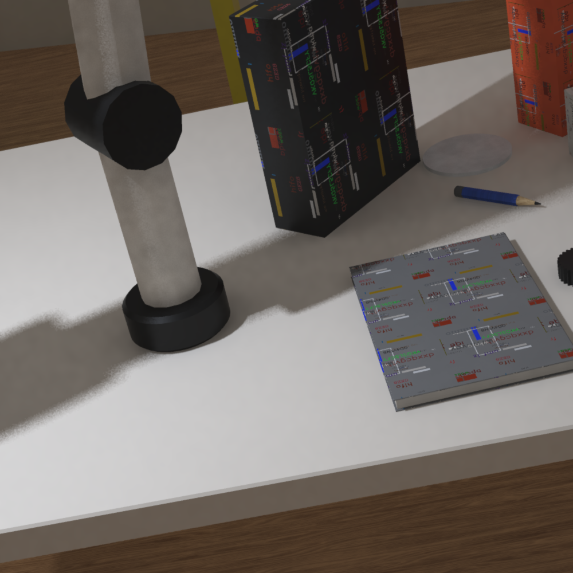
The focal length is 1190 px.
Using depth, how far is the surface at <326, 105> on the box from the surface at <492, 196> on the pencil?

Around 176 mm

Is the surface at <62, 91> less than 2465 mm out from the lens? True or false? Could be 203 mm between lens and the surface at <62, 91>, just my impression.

False

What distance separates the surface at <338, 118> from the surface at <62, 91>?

Around 2820 mm

